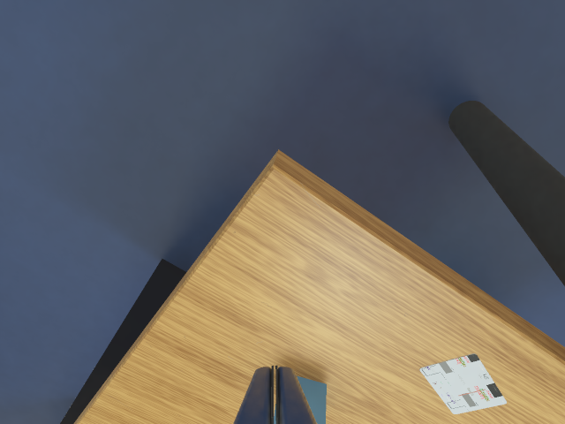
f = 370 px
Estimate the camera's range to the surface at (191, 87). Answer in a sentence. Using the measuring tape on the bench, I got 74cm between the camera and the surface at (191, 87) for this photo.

That's 74cm.

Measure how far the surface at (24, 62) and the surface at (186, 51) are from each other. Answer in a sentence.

It comes to 35cm.

